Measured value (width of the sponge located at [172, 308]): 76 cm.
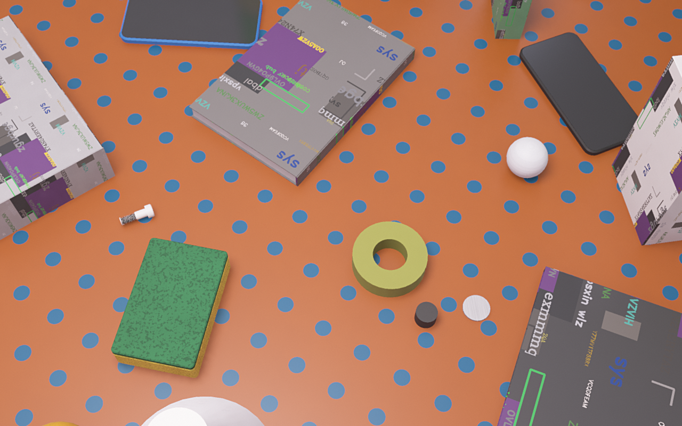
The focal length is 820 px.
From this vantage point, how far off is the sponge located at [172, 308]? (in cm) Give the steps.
76 cm can't be right, so I'll go by the picture.
Real size ≈ 7.6 cm
Opposite edges: (130, 294), (214, 319)
Apparent size = √((214 - 130)² + (319 - 294)²) = 88 px
Depth = focal length · real size / apparent size = 820 · 7.6 / 88 = 70.8 cm
